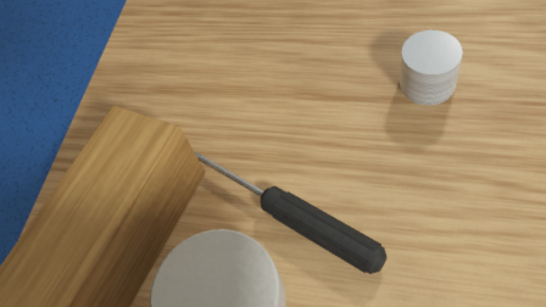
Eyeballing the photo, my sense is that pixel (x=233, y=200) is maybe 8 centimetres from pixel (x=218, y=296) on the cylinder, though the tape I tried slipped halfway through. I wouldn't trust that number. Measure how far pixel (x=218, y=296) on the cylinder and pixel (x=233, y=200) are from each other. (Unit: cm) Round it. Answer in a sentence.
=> Taking depth into account, pixel (x=218, y=296) on the cylinder and pixel (x=233, y=200) are 6 centimetres apart.
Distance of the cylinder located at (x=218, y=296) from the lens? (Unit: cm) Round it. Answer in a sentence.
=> The depth of the cylinder located at (x=218, y=296) is 23 centimetres.
